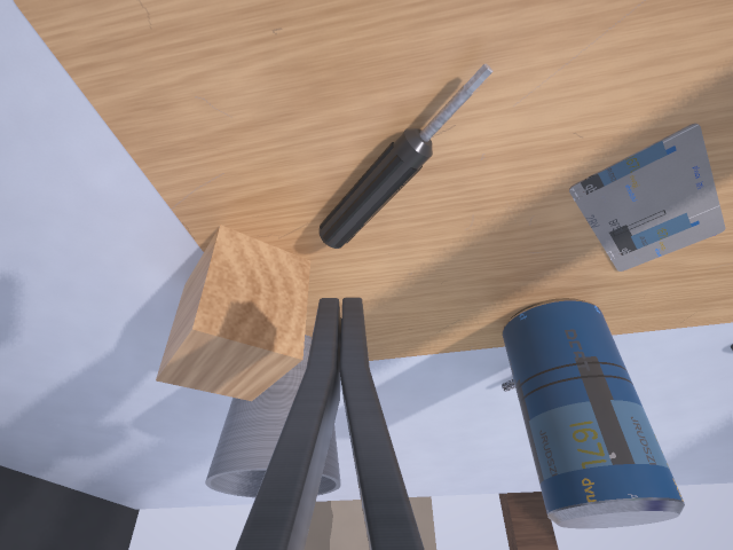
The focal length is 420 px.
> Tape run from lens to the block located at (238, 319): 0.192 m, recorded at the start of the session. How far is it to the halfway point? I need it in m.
0.096 m.
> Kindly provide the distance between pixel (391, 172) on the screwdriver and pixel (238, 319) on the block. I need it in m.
0.094 m.
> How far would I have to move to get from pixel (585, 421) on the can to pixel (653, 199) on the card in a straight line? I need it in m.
0.118 m.
